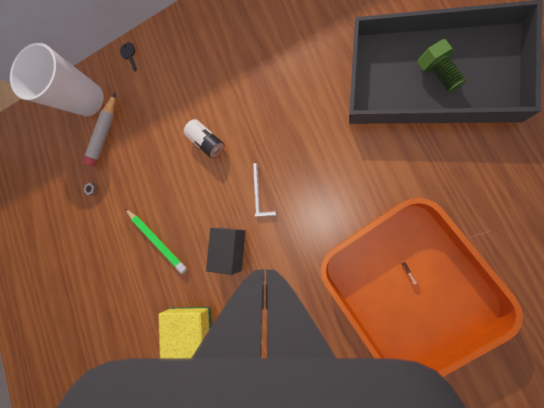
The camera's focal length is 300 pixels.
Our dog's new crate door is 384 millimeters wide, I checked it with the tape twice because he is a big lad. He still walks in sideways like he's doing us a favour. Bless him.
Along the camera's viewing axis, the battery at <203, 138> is 376 millimeters out.
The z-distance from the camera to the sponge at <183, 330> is 357 millimeters.
